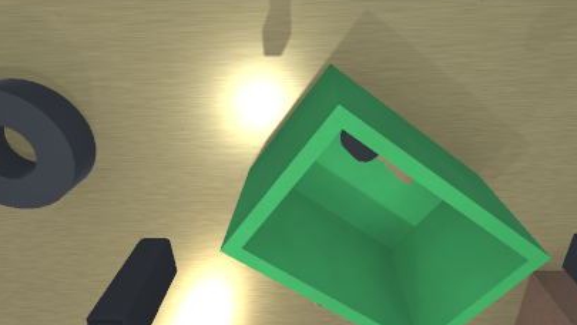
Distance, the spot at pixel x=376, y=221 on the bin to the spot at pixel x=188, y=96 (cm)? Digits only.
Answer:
13.8
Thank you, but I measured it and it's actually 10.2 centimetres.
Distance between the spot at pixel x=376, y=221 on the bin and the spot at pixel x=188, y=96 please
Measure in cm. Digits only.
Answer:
10.2
